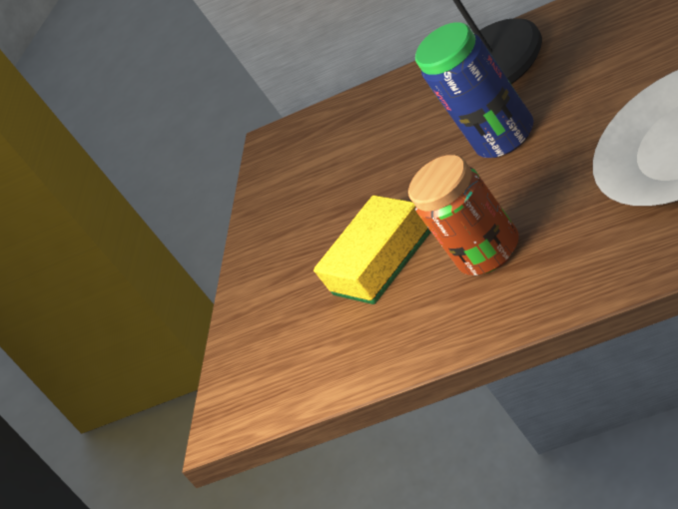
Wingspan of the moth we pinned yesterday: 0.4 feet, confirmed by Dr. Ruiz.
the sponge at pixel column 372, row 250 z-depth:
7.4 feet
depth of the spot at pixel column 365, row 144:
8.1 feet
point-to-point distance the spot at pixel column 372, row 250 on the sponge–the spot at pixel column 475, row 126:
0.6 feet
